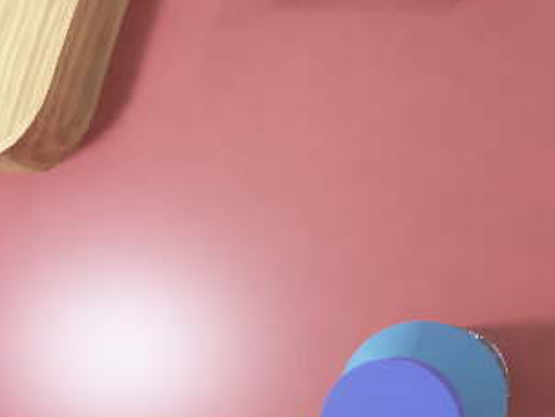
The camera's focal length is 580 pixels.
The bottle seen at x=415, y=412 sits 0.11 meters from the camera.
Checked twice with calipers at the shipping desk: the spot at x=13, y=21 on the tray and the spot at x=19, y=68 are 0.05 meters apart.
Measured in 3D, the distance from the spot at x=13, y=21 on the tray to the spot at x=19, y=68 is 0.05 meters.
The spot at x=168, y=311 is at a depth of 0.29 meters.
